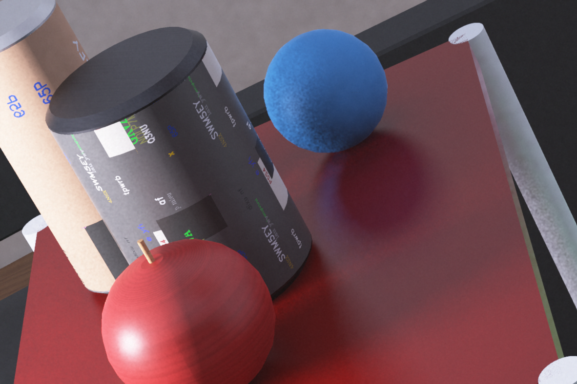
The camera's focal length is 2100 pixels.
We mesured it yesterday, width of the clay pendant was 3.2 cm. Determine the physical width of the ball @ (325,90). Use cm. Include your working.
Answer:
Depth ≈ 95.0 cm
Opposite edges: (270, 118), (380, 63)
Size in the image = sqrt((380 - 270)^2 + (118 - 63)^2) = 123 px
Actual size = depth * size in the image / focal length = 95.0 * 123 / 2100 = 5.6 cm
